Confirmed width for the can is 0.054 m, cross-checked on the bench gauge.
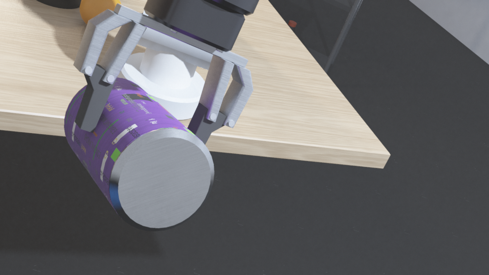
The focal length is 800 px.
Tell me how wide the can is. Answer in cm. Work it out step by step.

Real size = 5.4 cm (given)
No estimate is needed, so the answer is 5.4 cm.
